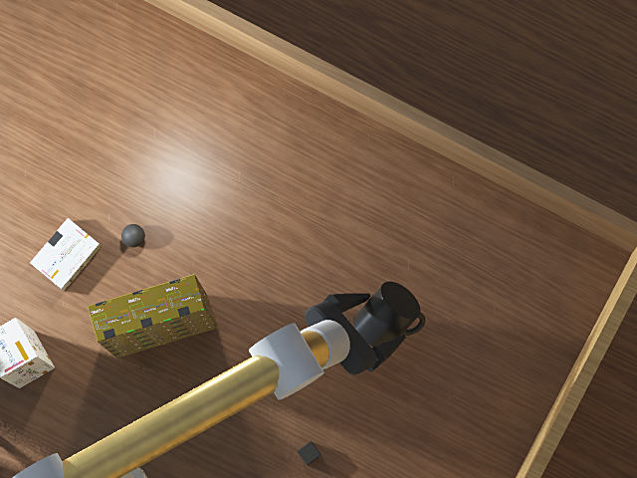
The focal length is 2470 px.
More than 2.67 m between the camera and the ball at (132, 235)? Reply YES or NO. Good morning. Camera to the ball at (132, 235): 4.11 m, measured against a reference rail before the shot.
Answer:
YES
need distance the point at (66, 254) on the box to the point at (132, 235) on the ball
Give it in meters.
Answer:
roughly 0.12 m
